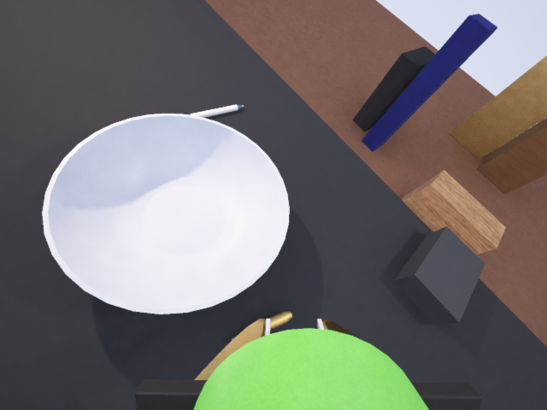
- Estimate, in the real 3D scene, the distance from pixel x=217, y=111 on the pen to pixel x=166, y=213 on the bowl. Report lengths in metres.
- 0.161m
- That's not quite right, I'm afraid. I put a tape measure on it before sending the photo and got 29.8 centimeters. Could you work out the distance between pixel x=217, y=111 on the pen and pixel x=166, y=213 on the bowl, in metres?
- 0.298m
